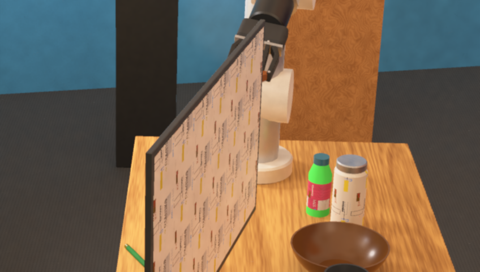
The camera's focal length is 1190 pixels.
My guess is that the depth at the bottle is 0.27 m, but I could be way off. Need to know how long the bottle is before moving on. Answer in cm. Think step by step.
Distance from the camera ≈ 222.1 cm
Edge pixels: (317, 217), (321, 153)
Apparent span = √((321 − 317)² + (217 − 153)²) = 64 px
True span = distance from the camera × apparent span ÷ focal length = 222.1 × 64 ÷ 1190 = 11.9 cm
